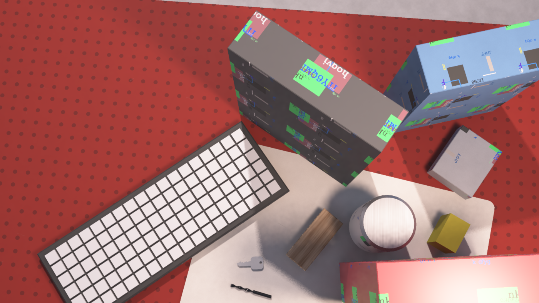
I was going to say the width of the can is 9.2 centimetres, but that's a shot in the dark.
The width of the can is 7.3 centimetres.
